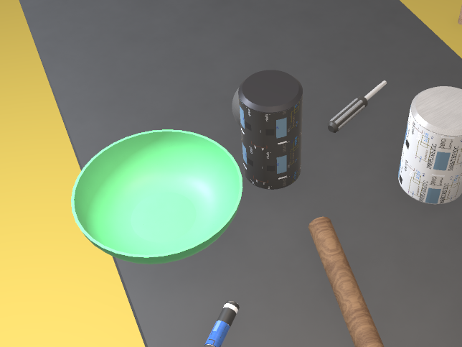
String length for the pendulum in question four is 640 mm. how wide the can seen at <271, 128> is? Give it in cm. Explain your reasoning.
Distance from the camera ≈ 69.1 cm
Endpoints: (241, 129), (301, 129)
Span in the image = 301 - 241 = 60 px
Focal length ≈ 660 px
True span = distance from the camera * span in the image / focal length = 69.1 * 60 / 660 = 6.3 cm
